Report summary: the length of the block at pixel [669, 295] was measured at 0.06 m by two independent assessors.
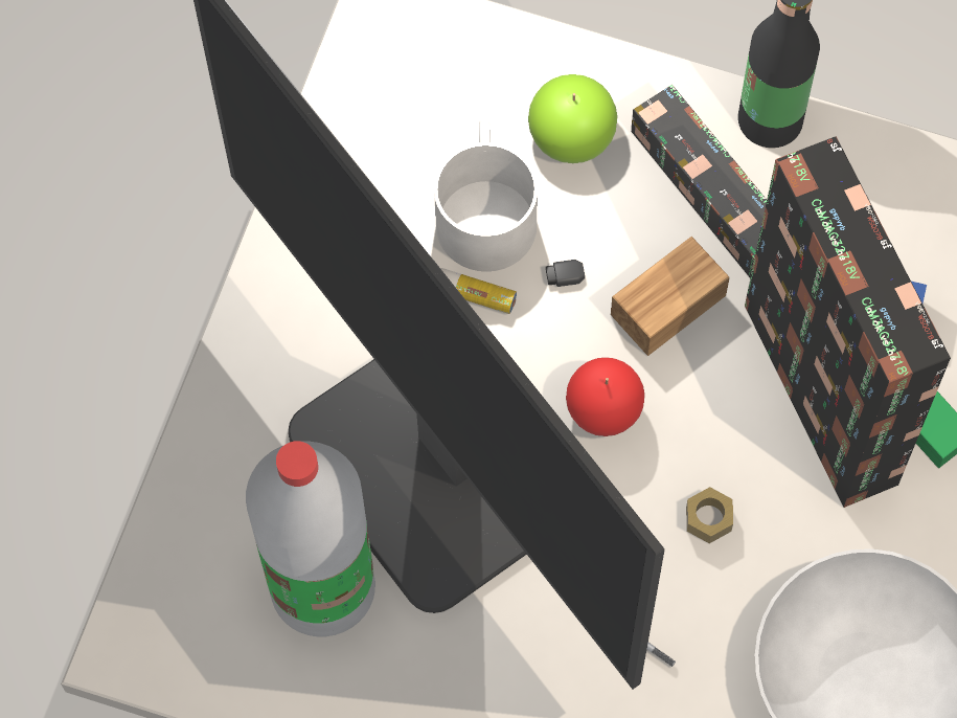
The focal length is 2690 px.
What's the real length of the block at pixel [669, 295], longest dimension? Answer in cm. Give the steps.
Actual size = 6.0 cm (your figure)
There's nothing to calculate: the length is 6.0 cm.
